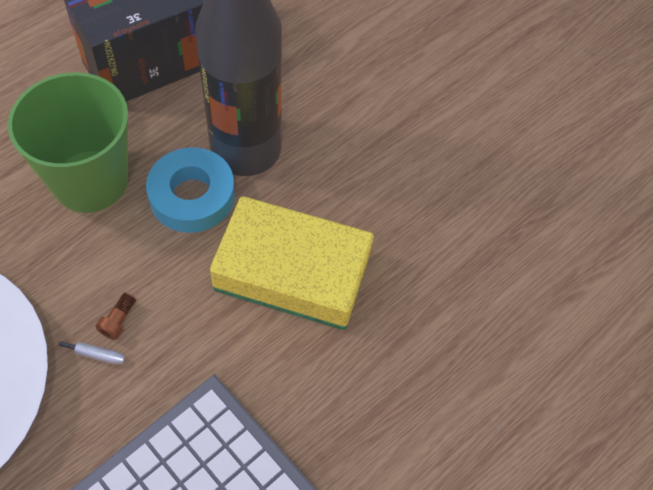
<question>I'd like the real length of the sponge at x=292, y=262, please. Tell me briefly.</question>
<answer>around 0.106m</answer>
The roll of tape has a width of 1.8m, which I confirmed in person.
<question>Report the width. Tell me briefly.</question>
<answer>I think there's been a mix-up: it looks like 0.068m, not 1.8m.</answer>
